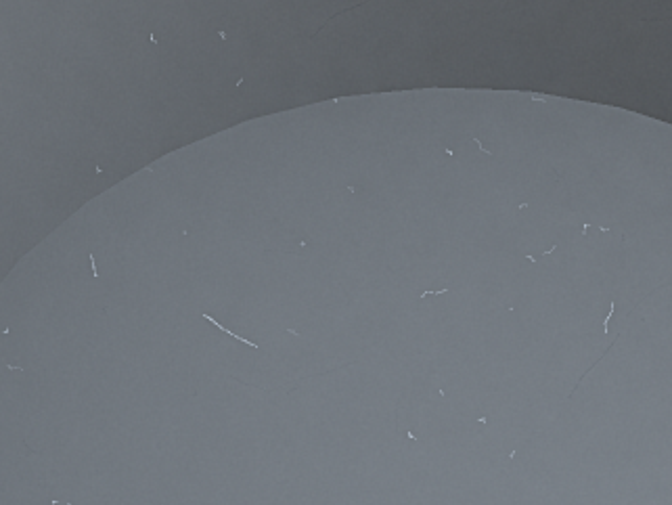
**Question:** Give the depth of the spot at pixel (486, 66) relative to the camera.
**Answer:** Roughly 93.4 cm

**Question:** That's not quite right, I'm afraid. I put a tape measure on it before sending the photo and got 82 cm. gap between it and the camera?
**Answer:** 82 cm

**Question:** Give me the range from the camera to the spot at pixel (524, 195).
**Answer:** Roughly 81 cm

